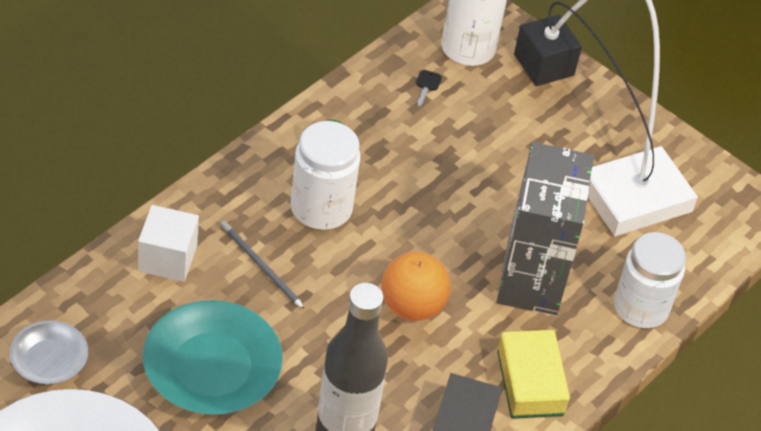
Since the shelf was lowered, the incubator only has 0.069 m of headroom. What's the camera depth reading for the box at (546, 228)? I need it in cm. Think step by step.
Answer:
True span ≈ 18.2 cm
Endpoints: (527, 308), (565, 149)
Apparent span = sqrt((565 - 527)^2 + (308 - 149)^2) = 163 px
Focal length ≈ 1980 px
Depth = focal length * true span / apparent span = 1980 * 18.2 / 163 = 221.1 cm
